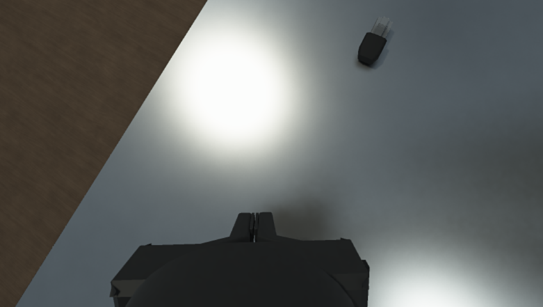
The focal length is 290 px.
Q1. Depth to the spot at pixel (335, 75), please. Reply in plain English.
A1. About 230 millimeters.

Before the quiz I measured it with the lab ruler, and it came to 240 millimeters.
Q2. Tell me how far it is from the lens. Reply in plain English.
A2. You said it's 240 millimeters.

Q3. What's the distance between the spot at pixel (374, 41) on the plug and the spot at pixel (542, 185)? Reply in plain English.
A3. It comes to 157 millimeters.

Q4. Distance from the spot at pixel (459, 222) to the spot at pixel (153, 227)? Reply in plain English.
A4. It comes to 238 millimeters.

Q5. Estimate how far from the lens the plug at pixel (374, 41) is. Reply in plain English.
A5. Depth: 226 millimeters.

